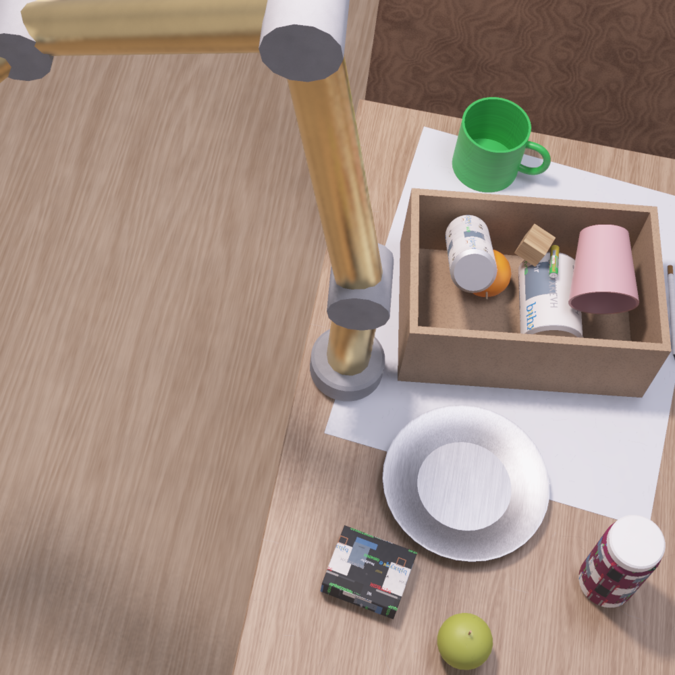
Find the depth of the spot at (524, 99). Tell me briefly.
I'd estimate 218 centimetres.
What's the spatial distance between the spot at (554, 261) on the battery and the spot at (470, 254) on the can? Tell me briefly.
roughly 15 centimetres
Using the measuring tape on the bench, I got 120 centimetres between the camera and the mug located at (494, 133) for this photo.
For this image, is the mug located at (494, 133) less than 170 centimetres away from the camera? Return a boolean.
True
